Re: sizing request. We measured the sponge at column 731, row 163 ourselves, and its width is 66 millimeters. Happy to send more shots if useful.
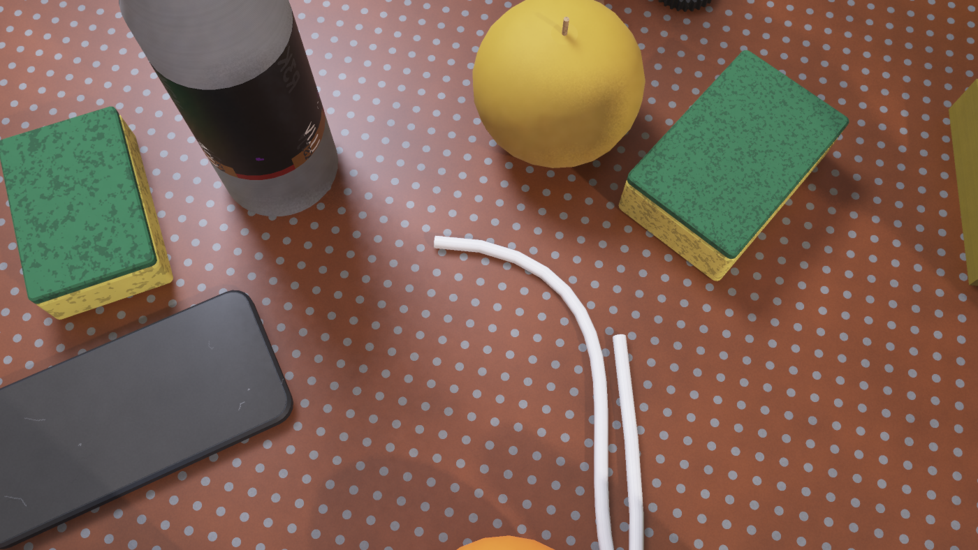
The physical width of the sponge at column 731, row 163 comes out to 66 millimeters.
